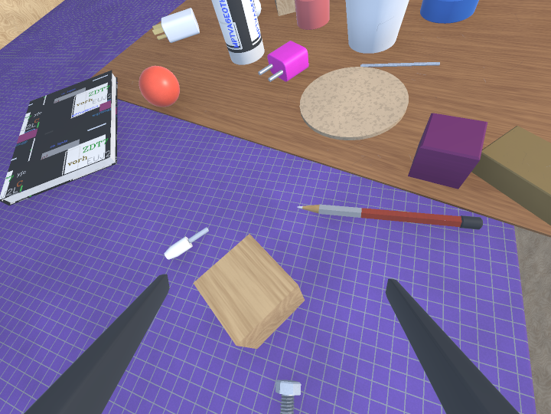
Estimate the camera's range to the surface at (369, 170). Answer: 21.5cm
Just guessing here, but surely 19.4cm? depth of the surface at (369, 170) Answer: 21.5cm
